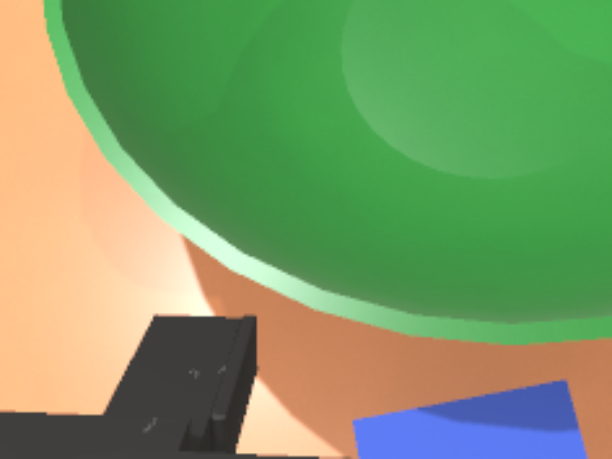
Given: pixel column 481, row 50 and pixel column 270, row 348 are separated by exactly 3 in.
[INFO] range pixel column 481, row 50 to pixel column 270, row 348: 3 in
